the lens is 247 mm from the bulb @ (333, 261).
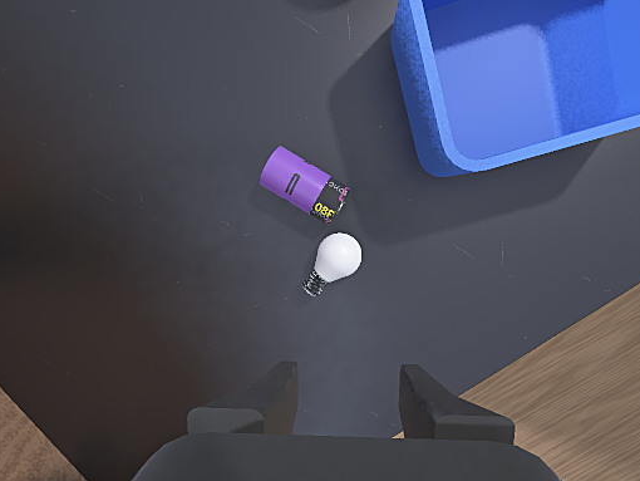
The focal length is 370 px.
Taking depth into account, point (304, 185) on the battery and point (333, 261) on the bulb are 53 mm apart.
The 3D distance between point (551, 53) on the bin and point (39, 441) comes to 483 mm.
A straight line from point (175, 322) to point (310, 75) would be 208 mm long.
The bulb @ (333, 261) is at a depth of 247 mm.
